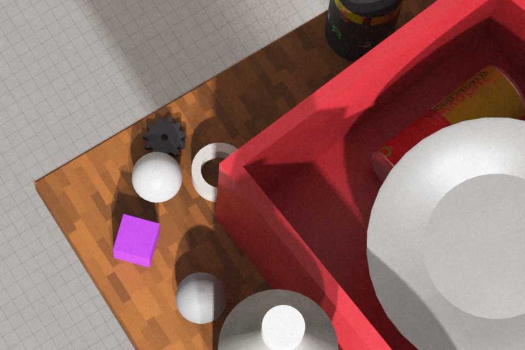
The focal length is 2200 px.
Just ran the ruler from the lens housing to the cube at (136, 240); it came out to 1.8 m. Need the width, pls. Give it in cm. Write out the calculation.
Depth = 180.0 cm (from the question)
Edges: (117, 235), (155, 245)
Span in pixels = √((155 - 117)² + (245 - 235)²) = 39 px
Actual span = depth · span in pixels / focal length = 180.0 · 39 / 2200 = 3.2 cm
